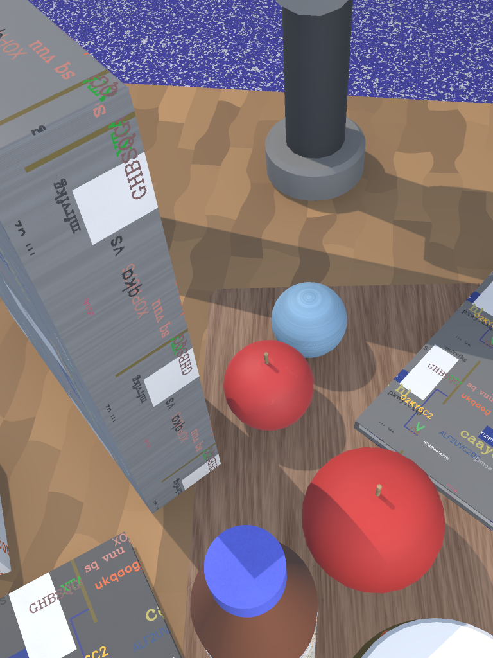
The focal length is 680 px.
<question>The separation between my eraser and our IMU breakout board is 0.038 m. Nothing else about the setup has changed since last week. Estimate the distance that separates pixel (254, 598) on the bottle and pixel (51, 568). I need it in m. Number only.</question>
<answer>0.224</answer>
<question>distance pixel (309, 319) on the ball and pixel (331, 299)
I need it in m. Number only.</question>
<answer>0.022</answer>
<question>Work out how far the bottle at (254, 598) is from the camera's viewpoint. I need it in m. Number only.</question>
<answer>0.242</answer>
